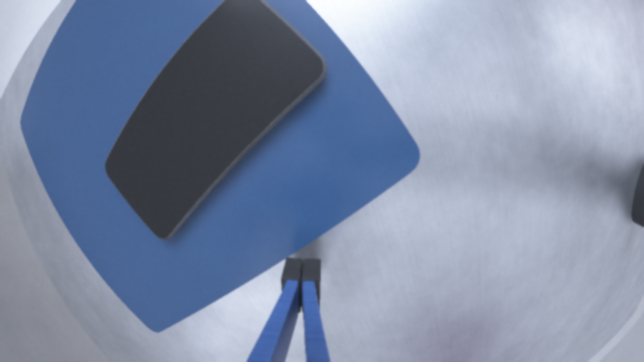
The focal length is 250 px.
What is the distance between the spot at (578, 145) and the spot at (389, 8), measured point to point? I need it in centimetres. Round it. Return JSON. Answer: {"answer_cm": 18}
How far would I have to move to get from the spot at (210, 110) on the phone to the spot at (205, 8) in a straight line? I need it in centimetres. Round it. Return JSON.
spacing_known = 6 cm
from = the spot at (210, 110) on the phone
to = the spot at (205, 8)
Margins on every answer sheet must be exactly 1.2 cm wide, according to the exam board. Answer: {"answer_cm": 6}
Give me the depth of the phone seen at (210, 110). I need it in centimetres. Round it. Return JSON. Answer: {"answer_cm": 11}
